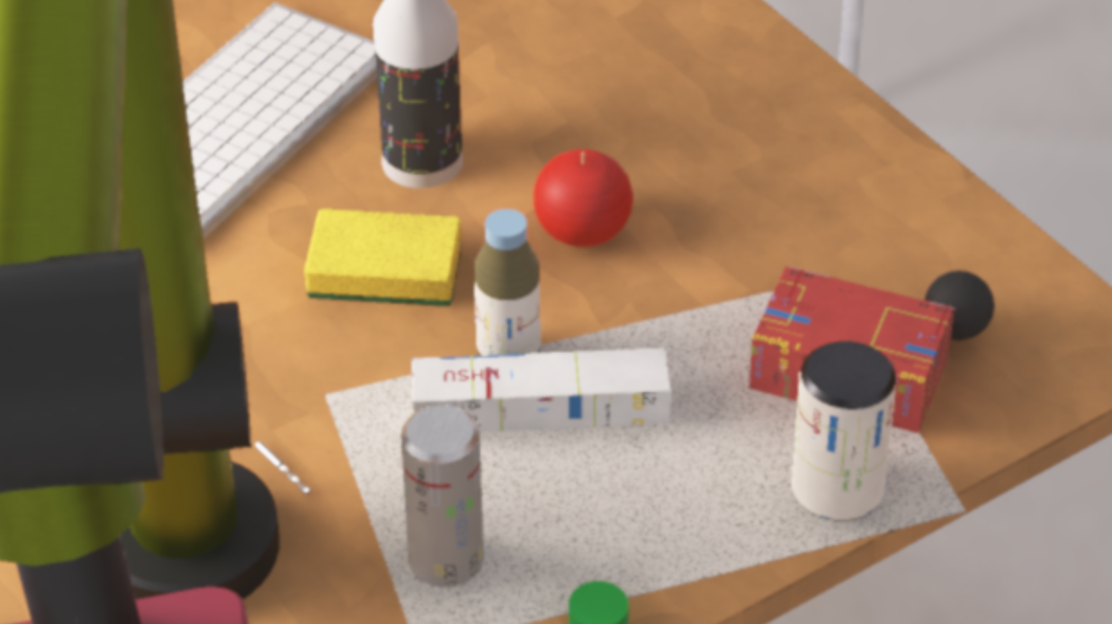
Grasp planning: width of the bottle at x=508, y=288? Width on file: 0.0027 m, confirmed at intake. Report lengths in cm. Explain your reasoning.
0.0027 m can't be right, so I'll go by the picture.
Distance ≈ 194.9 cm
Opposite edges: (475, 282), (538, 282)
Apparent size = 538 - 475 = 63 px
Focal length ≈ 2660 px
Physical size = distance · apparent size / focal length = 194.9 · 63 / 2660 = 4.6 cm
